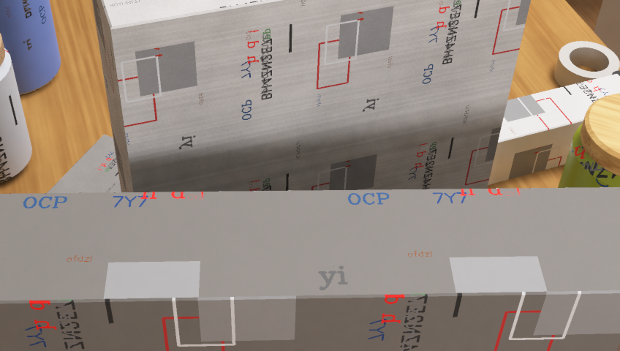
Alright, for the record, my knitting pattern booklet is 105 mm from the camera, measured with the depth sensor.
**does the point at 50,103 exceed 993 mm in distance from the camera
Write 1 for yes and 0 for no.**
0

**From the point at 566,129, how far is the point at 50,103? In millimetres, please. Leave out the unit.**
392

